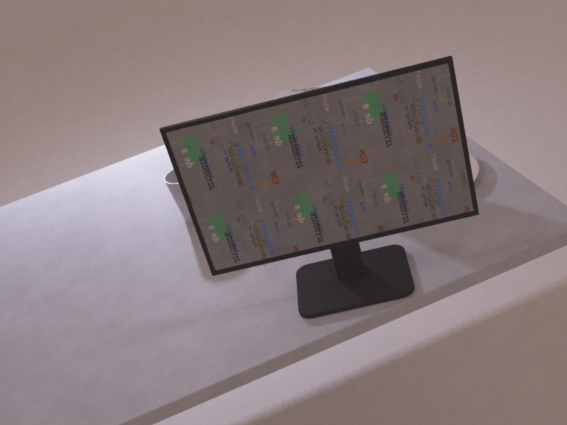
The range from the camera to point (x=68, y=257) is 2.09 metres.
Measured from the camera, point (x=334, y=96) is 1.52 metres away.
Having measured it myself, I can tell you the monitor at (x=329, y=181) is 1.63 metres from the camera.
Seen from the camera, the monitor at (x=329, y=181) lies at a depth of 1.63 metres.
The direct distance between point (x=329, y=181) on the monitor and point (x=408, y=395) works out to 0.94 metres.
